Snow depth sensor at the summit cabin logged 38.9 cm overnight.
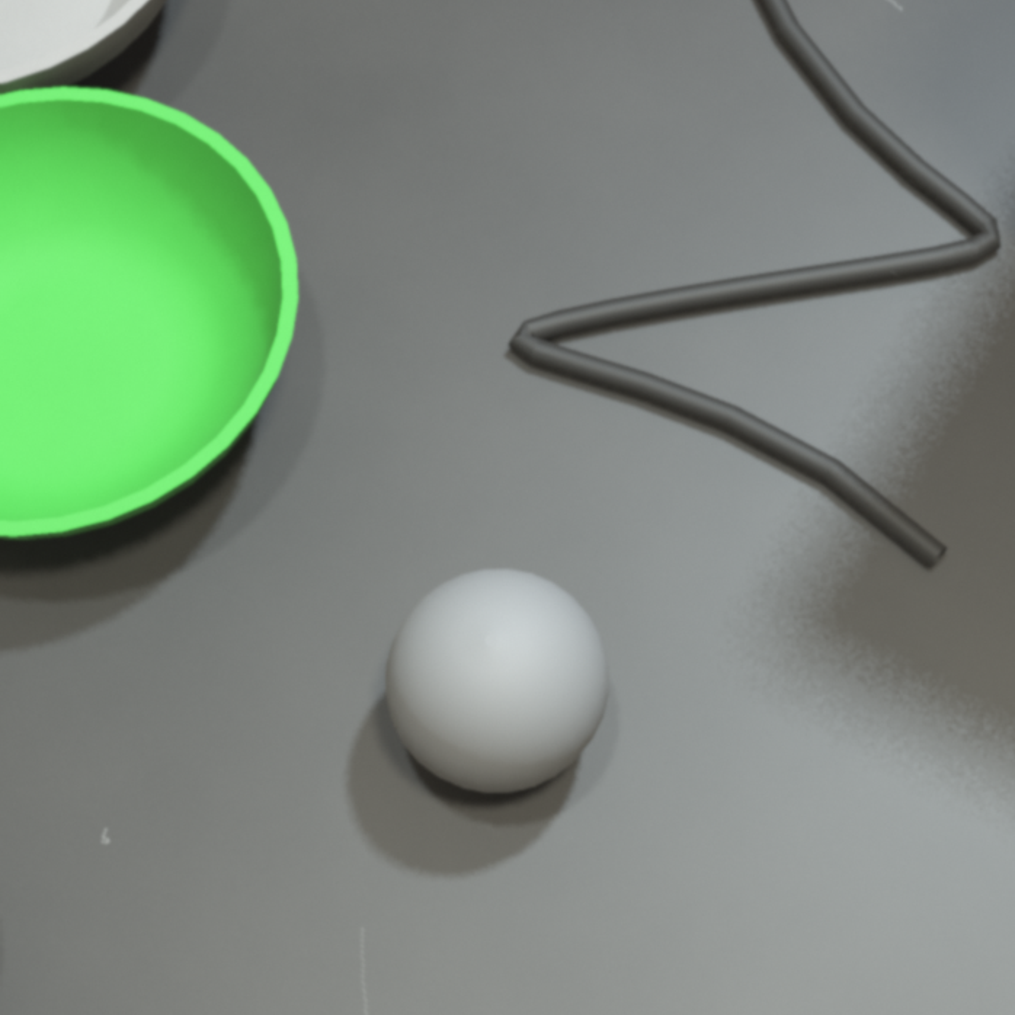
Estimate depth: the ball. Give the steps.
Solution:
Real size ≈ 4.2 cm
Endpoints: (386, 680), (608, 680)
Size in the image = 608 − 386 = 222 px
Focal length ≈ 2300 px
Distance = focal length × real size ÷ size in the image = 2300 × 4.2 ÷ 222 = 43.5 cm
